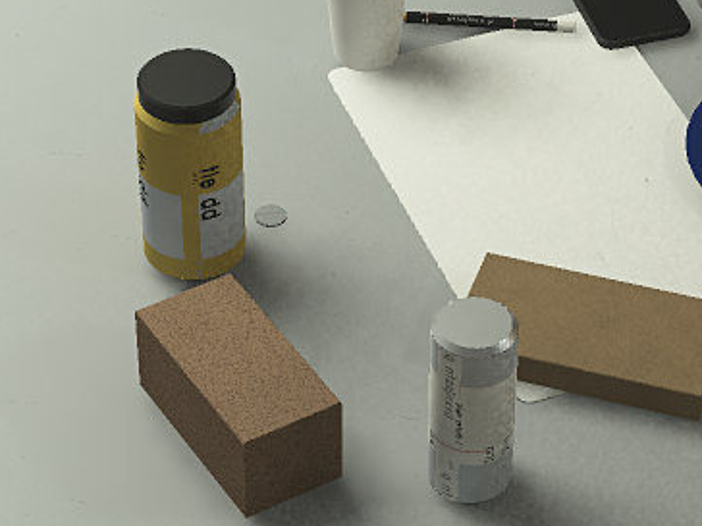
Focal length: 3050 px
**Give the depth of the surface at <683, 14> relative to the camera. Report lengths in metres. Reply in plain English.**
Seen from the camera, the surface at <683, 14> lies at a depth of 2.25 meters.

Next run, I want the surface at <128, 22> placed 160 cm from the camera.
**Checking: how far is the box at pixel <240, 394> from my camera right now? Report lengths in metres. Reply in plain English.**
The distance from the camera to the box at pixel <240, 394> is 1.88 meters.

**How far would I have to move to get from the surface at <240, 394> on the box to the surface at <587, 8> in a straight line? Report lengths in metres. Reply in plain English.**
Measured point to point, the surface at <240, 394> on the box and the surface at <587, 8> are 0.53 meters apart.

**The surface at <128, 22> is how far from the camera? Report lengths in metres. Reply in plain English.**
Seen from the camera, the surface at <128, 22> lies at a depth of 2.27 meters.

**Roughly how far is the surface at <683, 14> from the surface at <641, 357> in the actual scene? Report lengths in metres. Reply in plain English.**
A straight line from the surface at <683, 14> to the surface at <641, 357> would be 0.39 meters long.

